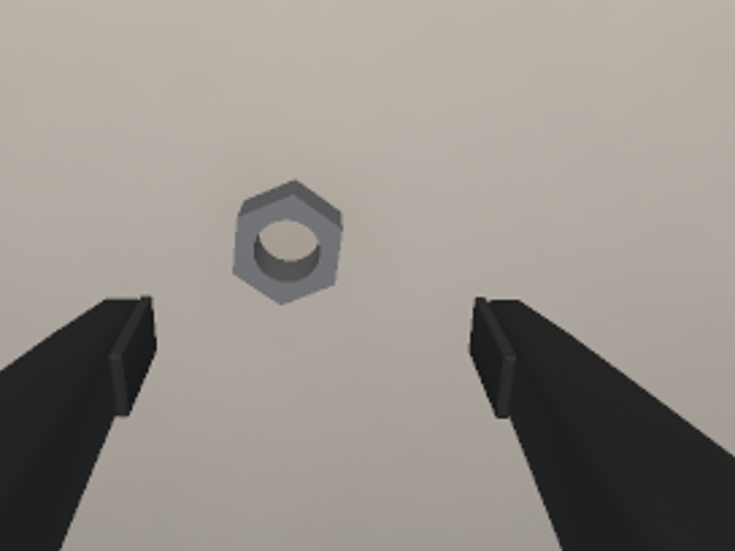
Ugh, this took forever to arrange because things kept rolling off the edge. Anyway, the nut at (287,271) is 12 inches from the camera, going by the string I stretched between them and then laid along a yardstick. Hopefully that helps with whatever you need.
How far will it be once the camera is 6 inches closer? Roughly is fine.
6 inches.
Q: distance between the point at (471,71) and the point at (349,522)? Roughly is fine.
About 11 inches.
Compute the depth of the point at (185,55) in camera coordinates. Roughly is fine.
About 11 inches.
